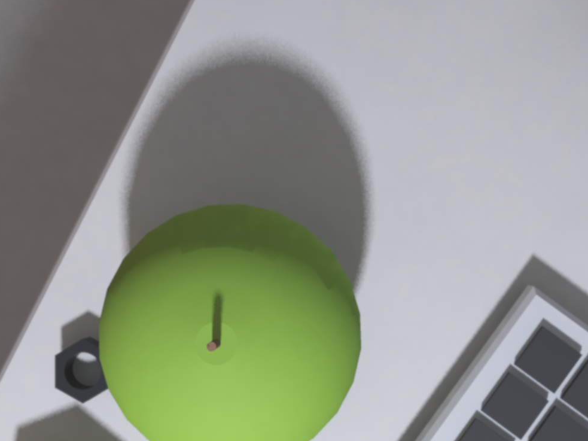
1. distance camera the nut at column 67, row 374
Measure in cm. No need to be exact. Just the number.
32
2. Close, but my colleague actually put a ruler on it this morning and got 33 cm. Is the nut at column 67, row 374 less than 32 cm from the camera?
no
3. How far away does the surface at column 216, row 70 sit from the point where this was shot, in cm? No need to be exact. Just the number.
34
